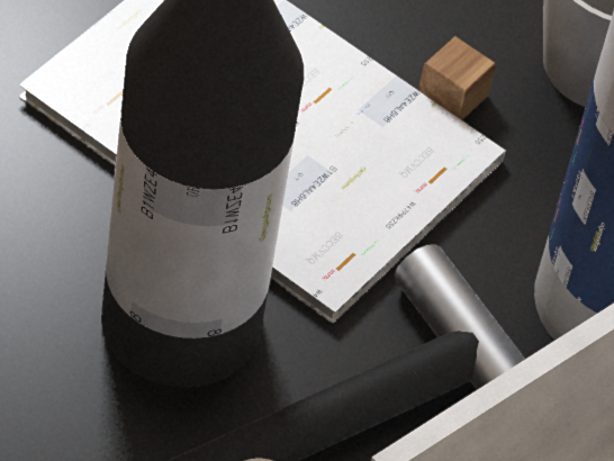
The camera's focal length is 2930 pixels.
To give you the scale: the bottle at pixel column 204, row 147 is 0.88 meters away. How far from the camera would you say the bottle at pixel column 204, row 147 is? Relative to the camera, the bottle at pixel column 204, row 147 sits at a depth of 0.88 meters.
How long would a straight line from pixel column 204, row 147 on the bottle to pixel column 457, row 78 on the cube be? Going straight from pixel column 204, row 147 on the bottle to pixel column 457, row 78 on the cube covers 0.19 meters.
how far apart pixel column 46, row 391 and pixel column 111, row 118 The 3D distance between pixel column 46, row 391 and pixel column 111, row 118 comes to 0.11 meters.
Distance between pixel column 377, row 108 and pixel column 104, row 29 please As the crow flies, pixel column 377, row 108 to pixel column 104, row 29 is 0.1 meters.
